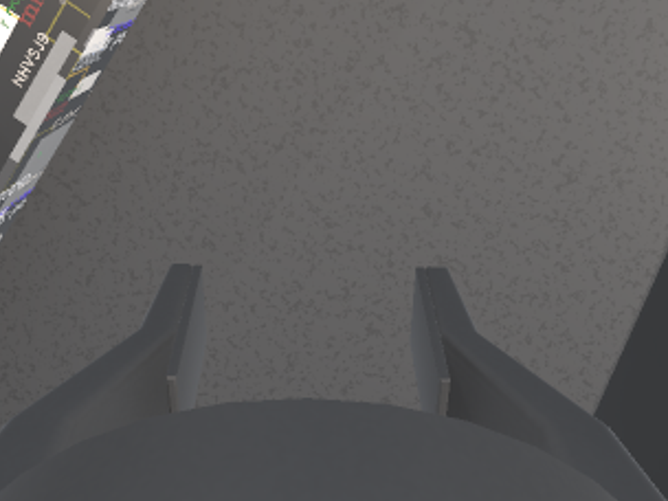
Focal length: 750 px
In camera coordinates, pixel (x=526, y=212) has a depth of 20cm.
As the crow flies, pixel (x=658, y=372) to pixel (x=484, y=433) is 72cm.
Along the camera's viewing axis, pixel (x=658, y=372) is 72cm out.
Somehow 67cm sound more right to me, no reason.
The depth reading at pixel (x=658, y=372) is 72cm.
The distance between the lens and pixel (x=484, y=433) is 6cm.
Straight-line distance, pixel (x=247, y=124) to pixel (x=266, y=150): 1cm.
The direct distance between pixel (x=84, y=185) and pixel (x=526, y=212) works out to 12cm.
